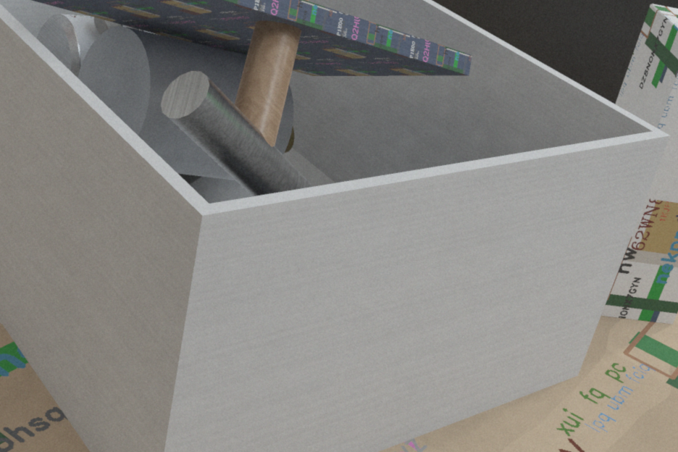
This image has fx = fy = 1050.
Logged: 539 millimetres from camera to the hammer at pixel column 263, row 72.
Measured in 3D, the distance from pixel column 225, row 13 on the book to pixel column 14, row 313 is 197 millimetres.
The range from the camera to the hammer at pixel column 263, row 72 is 539 millimetres.
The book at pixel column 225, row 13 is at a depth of 553 millimetres.
